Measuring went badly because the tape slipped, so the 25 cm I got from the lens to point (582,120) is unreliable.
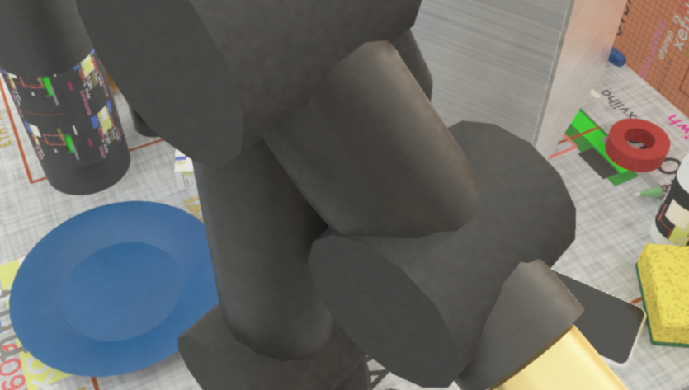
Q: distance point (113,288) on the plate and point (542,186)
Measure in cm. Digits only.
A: 44.4
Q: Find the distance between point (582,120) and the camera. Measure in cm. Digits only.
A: 85.2
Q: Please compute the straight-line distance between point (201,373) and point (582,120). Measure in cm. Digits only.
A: 52.5
